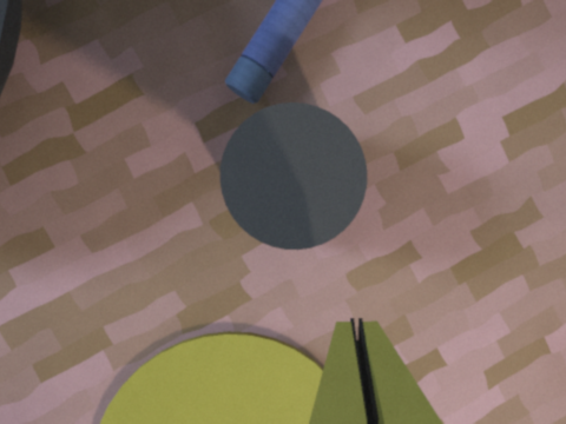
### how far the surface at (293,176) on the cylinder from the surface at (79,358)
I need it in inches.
4.3 in

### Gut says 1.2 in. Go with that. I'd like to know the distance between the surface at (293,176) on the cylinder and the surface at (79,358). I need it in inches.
4.3 in

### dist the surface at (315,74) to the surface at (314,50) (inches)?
0.4 in

